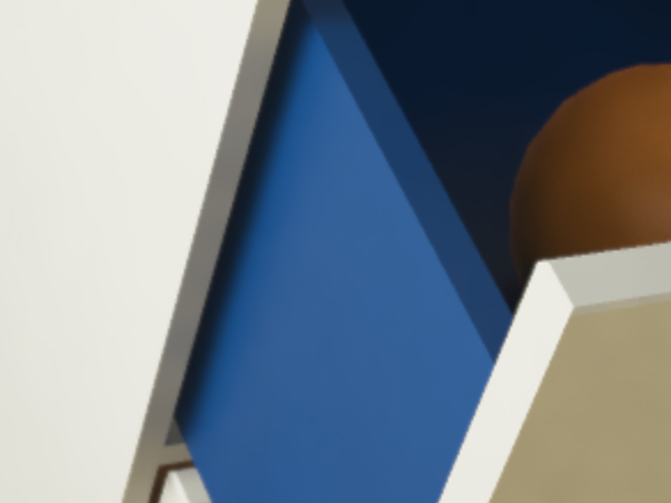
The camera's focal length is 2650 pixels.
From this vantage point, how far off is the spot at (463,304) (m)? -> ~0.46 metres.
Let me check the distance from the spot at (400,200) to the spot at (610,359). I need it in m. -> ~0.059 metres.
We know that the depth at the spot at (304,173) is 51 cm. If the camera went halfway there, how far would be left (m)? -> 0.255 metres.
